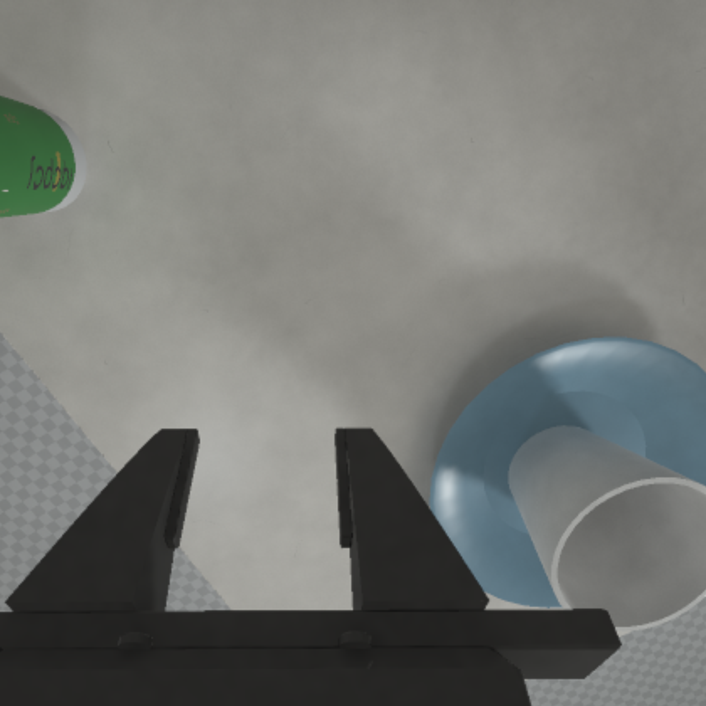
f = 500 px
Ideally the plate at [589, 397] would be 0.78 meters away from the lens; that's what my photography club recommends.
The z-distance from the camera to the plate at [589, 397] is 0.32 meters.
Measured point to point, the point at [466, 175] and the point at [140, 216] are 0.17 meters apart.
